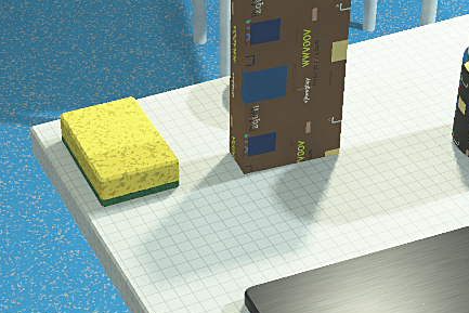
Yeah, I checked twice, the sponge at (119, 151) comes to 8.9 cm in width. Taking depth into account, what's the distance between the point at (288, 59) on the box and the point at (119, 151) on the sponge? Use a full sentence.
Taking depth into account, the point at (288, 59) on the box and the point at (119, 151) on the sponge are 18.8 cm apart.

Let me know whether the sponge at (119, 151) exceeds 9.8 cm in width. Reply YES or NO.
NO

